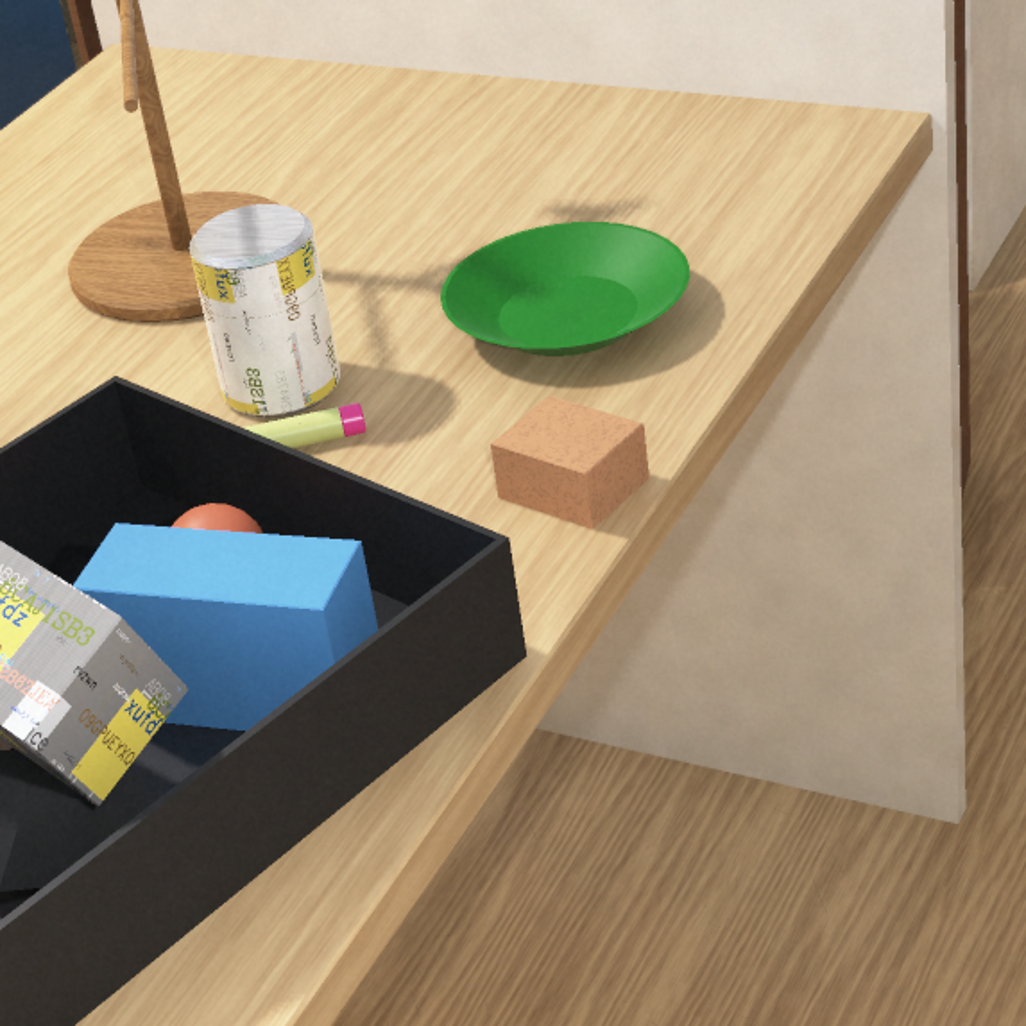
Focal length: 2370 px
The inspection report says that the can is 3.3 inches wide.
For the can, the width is 3.3 inches.
